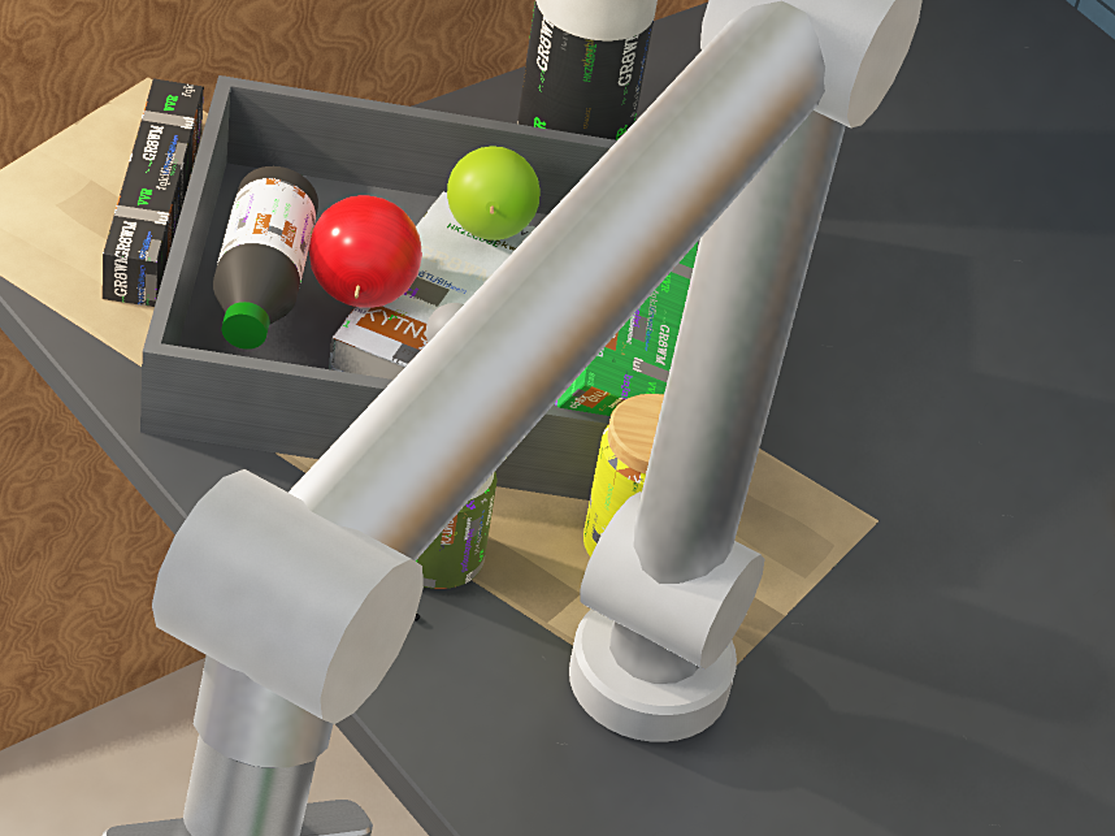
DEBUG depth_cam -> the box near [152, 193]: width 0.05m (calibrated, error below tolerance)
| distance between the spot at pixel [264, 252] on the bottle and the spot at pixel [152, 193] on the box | 0.18m |
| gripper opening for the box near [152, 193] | 0.05m |
